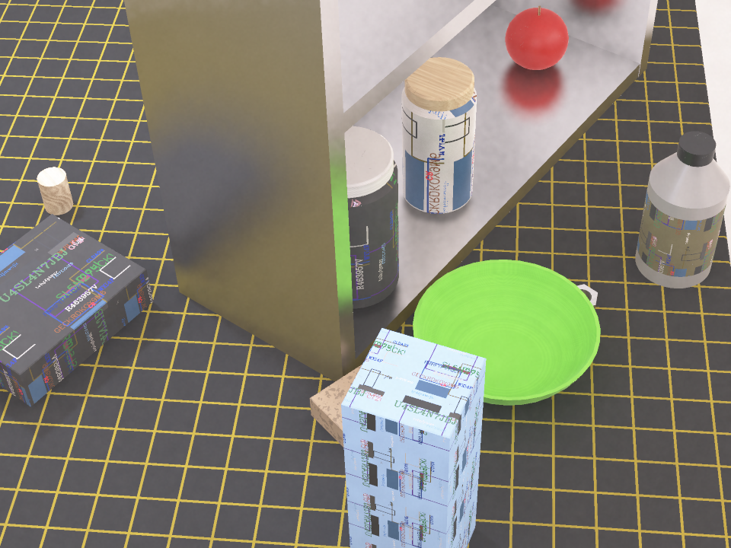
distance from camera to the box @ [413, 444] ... 82.5 cm
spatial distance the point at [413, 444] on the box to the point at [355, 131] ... 33 cm
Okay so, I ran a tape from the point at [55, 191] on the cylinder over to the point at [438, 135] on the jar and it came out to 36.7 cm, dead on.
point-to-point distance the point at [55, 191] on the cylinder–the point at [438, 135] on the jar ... 36.7 cm
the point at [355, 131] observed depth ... 106.4 cm
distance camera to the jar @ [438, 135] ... 112.8 cm
